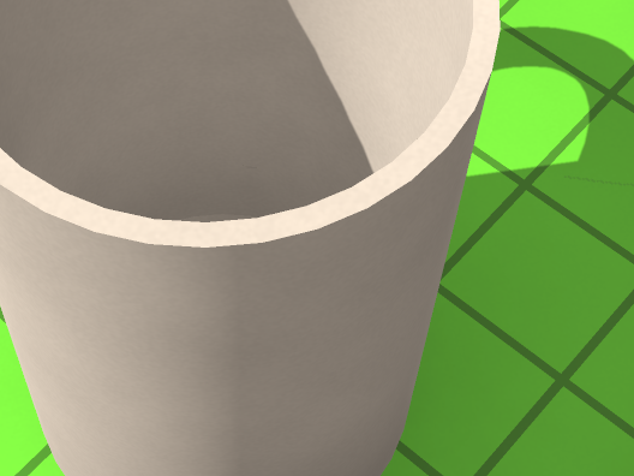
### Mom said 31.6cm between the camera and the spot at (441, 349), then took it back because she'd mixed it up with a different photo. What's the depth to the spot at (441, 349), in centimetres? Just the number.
24.7

